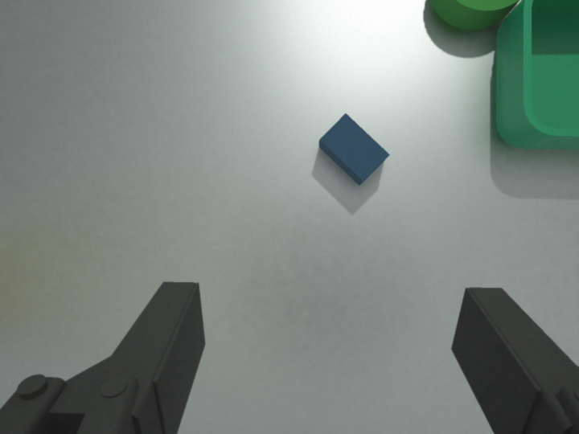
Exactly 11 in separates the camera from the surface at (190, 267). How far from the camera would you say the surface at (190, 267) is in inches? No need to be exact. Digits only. 11
